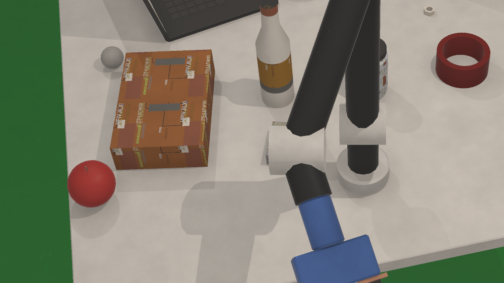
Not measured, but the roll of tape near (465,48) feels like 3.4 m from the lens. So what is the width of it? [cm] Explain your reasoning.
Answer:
Distance: about 177.1 cm
Endpoints: (436, 58), (489, 62)
Span in pixels = sqrt((489 - 436)^2 + (62 - 58)^2) = 53 px
Focal length: about 980 px
Actual span = distance * span in pixels / focal length = 177.1 * 53 / 980 = 9.6 cm
